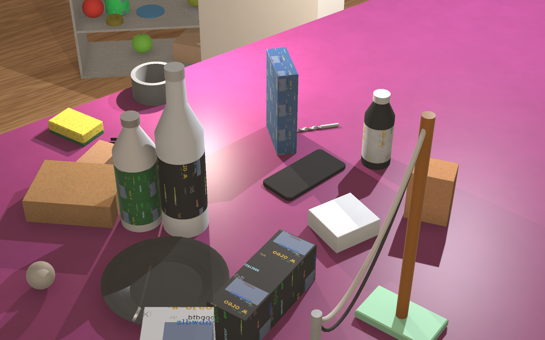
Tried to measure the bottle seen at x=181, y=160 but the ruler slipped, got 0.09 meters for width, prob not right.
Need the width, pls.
I'd say 0.08 meters.

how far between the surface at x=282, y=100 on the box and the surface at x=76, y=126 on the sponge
0.4 meters

